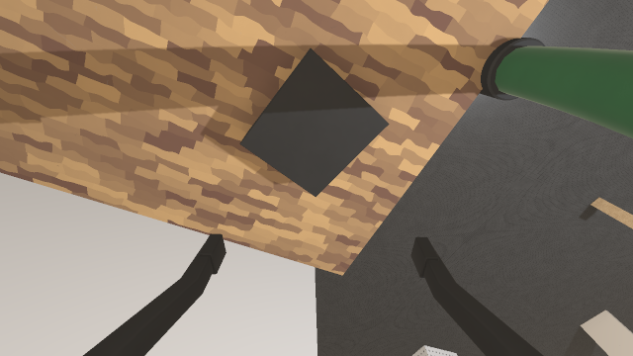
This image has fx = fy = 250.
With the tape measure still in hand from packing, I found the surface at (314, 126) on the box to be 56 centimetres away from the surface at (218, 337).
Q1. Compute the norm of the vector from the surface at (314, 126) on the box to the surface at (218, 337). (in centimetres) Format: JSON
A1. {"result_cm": 56}

